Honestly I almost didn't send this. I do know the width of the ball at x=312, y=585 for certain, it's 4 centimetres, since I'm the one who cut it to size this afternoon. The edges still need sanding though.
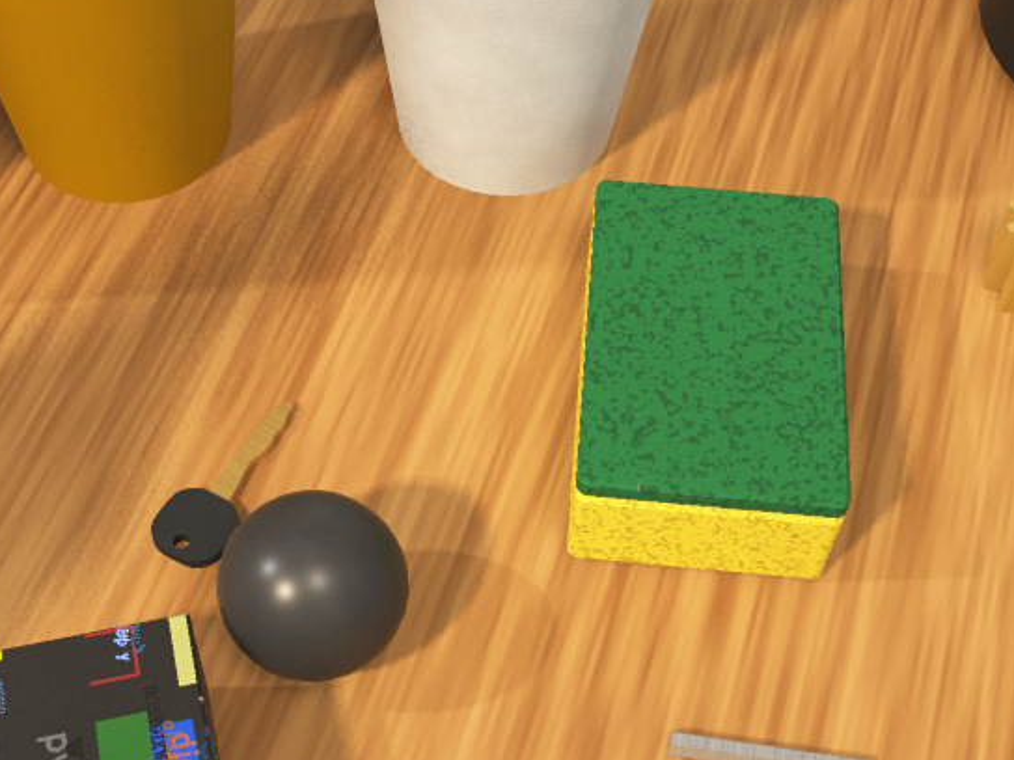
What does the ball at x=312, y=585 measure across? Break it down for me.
Actual span = 4.0 cm (your figure)
There's nothing to calculate: the width is 4.0 cm.
